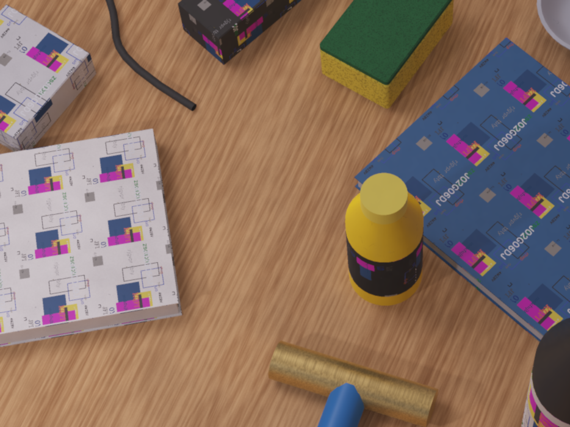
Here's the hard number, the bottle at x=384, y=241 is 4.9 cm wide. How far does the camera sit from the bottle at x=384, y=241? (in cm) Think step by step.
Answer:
Actual size = 4.9 cm (as stated)
Endpoints: (346, 239), (422, 239)
Apparent size = 422 - 346 = 76 px
Focal length ≈ 1640 px
Depth = focal length × actual size / apparent size = 1640 × 4.9 / 76 = 105.7 cm
